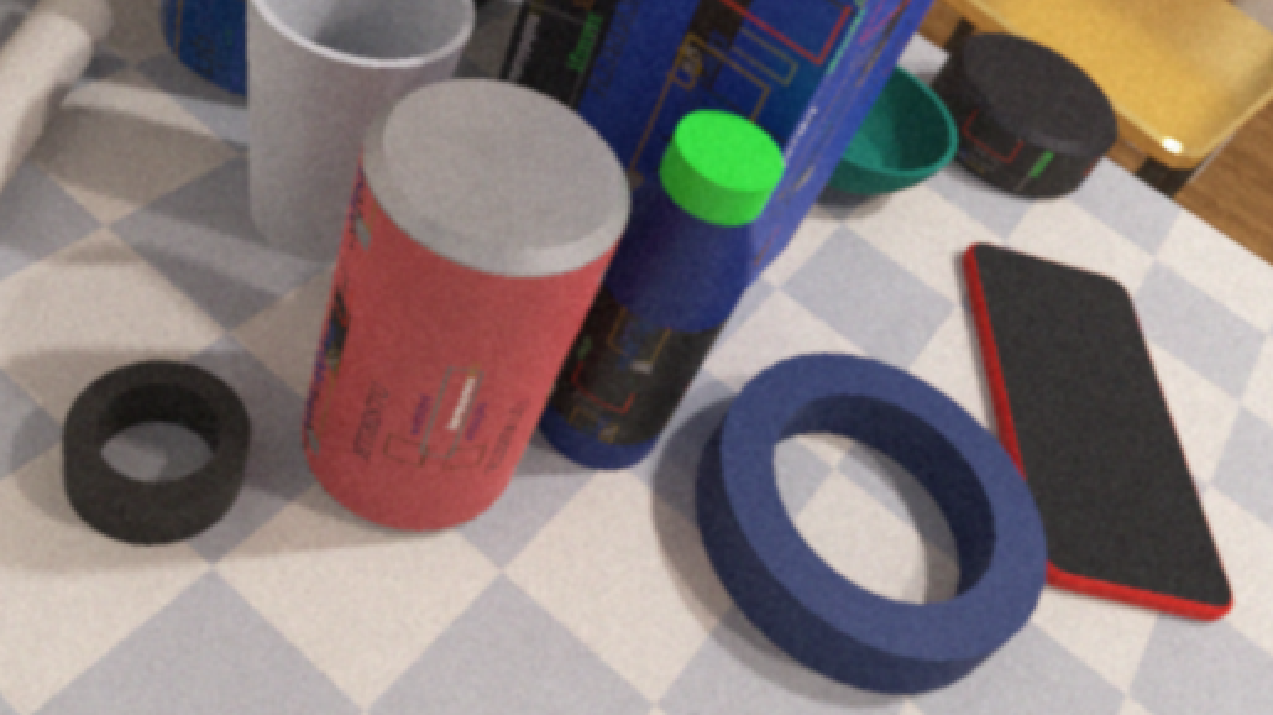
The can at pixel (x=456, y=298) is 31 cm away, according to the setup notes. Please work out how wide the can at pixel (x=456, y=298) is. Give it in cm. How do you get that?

Depth ≈ 31.0 cm (from the question)
Opposite edges: (332, 280), (573, 334)
Apparent size = sqrt((573 - 332)^2 + (334 - 280)^2) = 247 px
Focal length ≈ 1230 px
Real size = depth * apparent size / focal length = 31.0 * 247 / 1230 = 6.2 cm
